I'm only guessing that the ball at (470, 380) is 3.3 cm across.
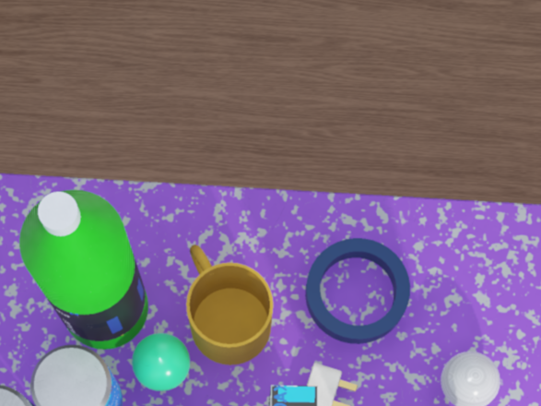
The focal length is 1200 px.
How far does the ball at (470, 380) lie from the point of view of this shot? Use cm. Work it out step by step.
Physical size ≈ 5.4 cm
Edges: (450, 360), (490, 400)
Size in pixels = sqrt((490 - 450)^2 + (400 - 360)^2) = 57 px
Depth = focal length * physical size / size in pixels = 1200 * 5.4 / 57 = 113.7 cm
